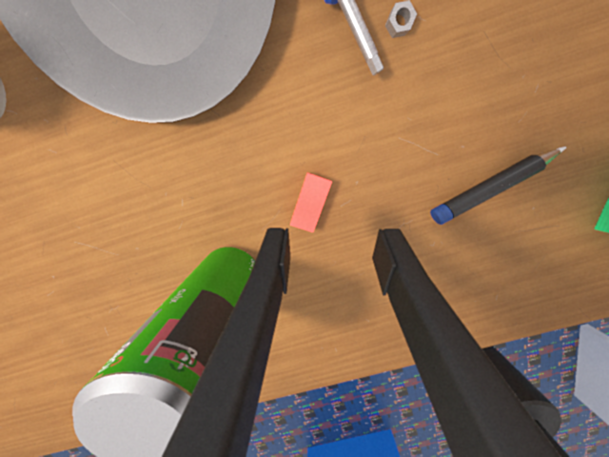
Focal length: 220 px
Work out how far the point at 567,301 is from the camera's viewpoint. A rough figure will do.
23 centimetres
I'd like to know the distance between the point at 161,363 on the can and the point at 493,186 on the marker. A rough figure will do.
25 centimetres
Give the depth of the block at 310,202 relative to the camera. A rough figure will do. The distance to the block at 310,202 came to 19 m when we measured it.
About 19 centimetres, going by the photo. Is 19 m a typo?
